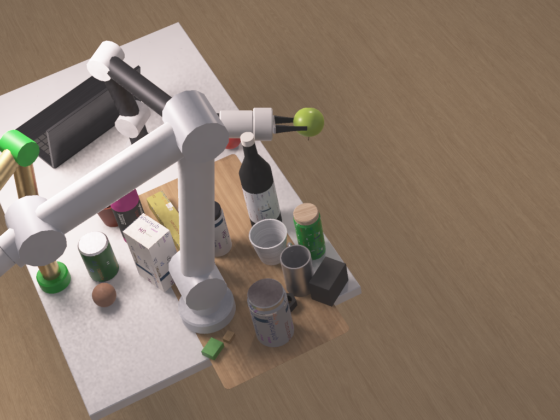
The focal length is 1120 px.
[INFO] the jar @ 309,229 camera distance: 2.53 m.
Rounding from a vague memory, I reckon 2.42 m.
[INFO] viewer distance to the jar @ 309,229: 2.53 m.
